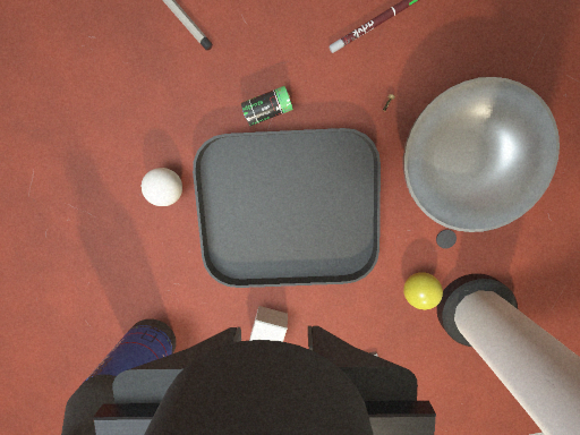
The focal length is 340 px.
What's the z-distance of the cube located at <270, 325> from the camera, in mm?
It's about 396 millimetres away.

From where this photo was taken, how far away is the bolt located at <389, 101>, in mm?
The depth is 372 millimetres.

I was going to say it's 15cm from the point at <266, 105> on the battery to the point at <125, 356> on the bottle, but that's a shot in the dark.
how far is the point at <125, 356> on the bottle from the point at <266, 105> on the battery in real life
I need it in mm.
Roughly 303 millimetres in a straight line.

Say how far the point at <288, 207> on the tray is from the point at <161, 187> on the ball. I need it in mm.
Estimated: 141 millimetres.

